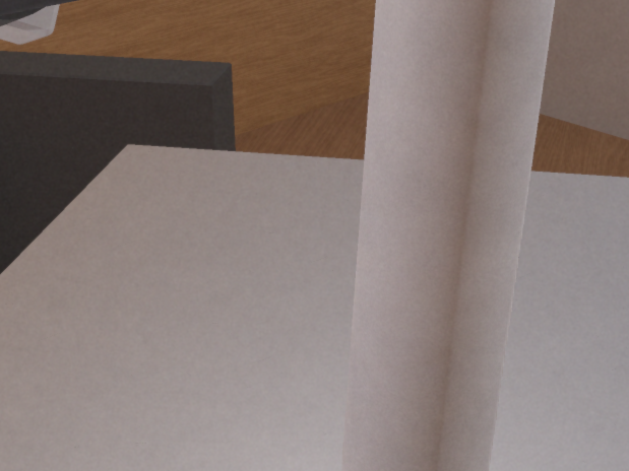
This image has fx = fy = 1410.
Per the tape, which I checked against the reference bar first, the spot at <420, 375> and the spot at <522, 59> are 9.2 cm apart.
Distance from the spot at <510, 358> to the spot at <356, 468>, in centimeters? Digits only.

54.8

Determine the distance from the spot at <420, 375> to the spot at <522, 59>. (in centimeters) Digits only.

9.2

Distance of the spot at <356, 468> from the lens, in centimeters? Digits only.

40.7

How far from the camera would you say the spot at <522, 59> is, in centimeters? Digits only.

33.7

